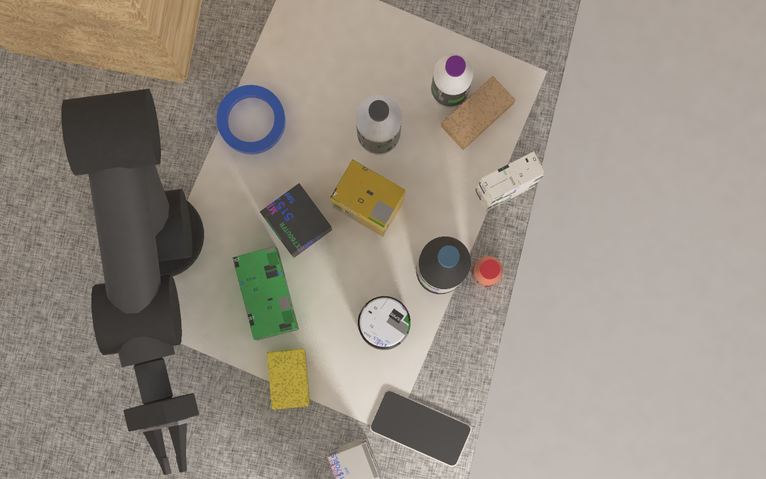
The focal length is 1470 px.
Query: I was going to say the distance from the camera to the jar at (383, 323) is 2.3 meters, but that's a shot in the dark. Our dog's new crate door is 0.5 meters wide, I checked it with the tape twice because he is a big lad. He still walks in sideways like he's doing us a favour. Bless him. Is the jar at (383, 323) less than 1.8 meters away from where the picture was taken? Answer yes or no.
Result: no
